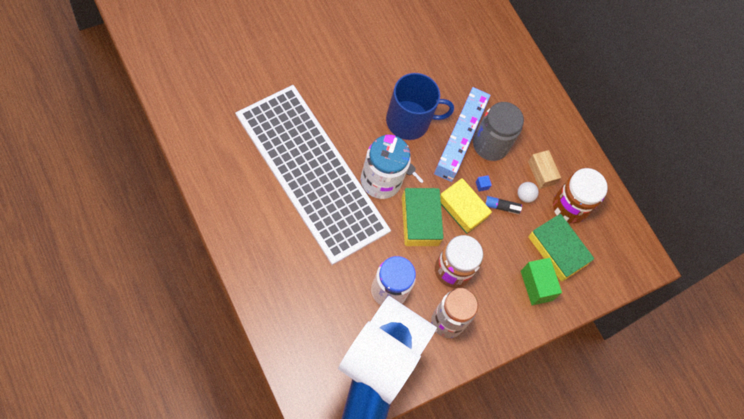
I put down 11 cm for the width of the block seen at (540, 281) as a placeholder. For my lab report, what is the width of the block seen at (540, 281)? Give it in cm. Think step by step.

Depth ~ 158.7 cm
Endpoints: (525, 286), (556, 276)
Apparent size = sqrt((556 - 525)**2 + (286 - 276)**2) = 33 px
Focal length ~ 860 px
True size = depth * apparent size / focal length = 158.7 * 33 / 860 = 6.1 cm
